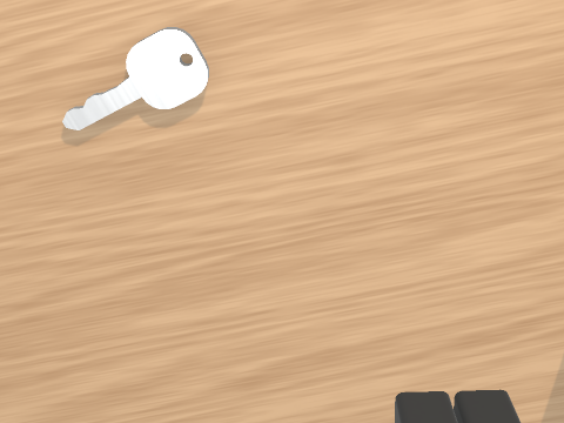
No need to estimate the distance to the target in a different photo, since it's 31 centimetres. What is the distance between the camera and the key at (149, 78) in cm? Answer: 23.9
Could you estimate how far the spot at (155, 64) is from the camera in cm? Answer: 23.7
